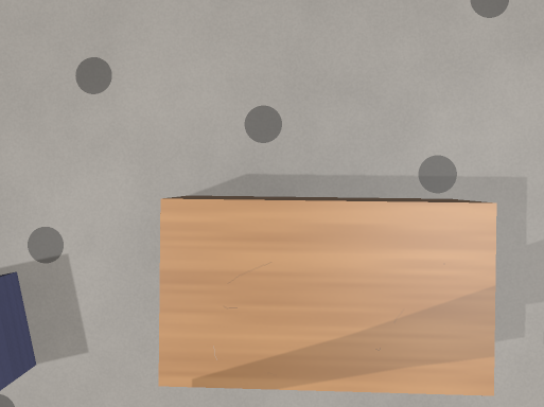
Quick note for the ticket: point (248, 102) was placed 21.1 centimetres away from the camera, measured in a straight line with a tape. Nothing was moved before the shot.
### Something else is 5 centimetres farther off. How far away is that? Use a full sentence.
That comes to 26.1 centimetres.

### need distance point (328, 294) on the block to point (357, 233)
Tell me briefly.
Straight-line distance, point (328, 294) on the block to point (357, 233): 2.1 centimetres.

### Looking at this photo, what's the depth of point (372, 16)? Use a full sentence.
Along the camera's viewing axis, point (372, 16) is 20.8 centimetres out.

